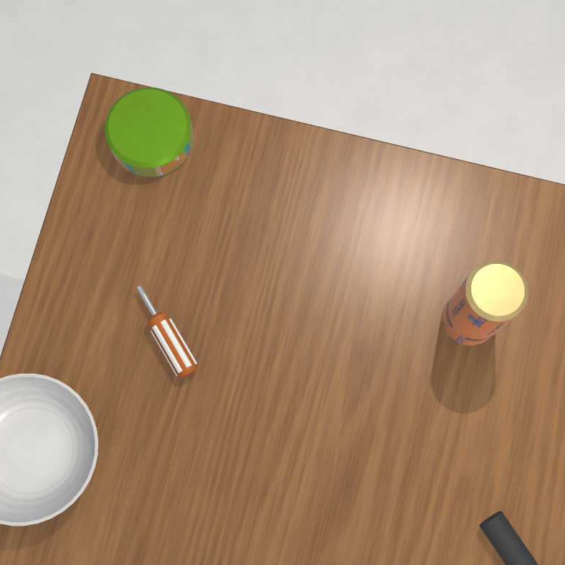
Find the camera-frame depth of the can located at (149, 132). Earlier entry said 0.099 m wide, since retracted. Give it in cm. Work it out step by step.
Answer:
Real size ≈ 8.3 cm
Edges: (107, 142), (190, 122)
Apparent size = √((190 - 107)² + (142 - 122)²) = 85 px
Focal length ≈ 960 px
Distance = focal length × real size / apparent size = 960 × 8.3 / 85 = 93.7 cm
